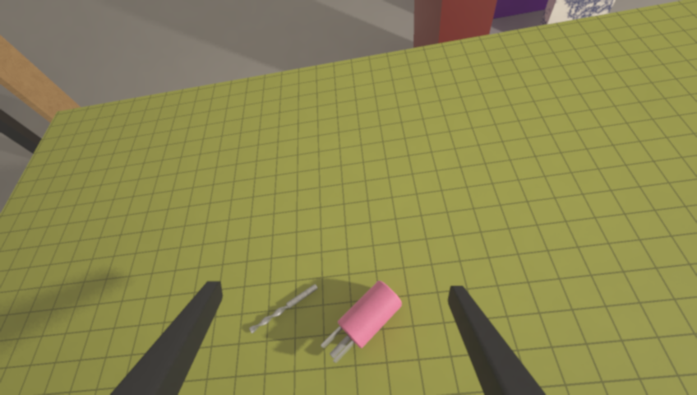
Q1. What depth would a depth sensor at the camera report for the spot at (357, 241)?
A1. 28 cm

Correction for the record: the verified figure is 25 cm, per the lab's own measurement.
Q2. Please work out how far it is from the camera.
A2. 25 cm

